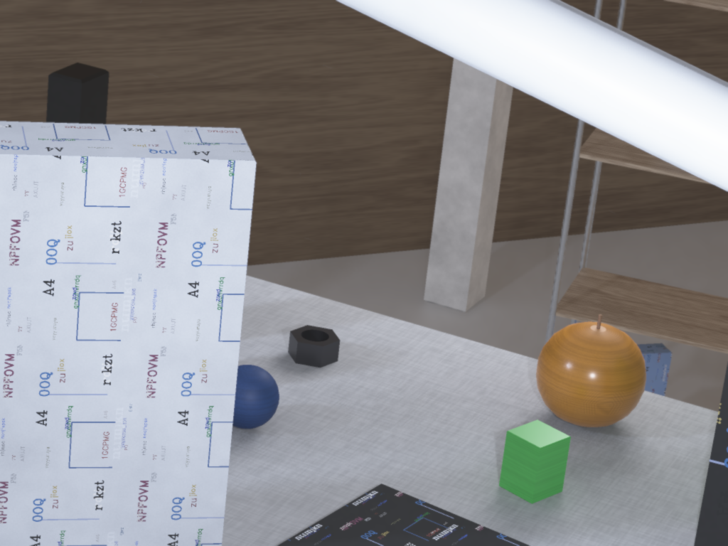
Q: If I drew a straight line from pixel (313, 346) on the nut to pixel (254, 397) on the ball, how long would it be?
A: 13 cm.
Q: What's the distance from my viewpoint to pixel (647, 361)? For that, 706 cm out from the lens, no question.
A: 706 cm.
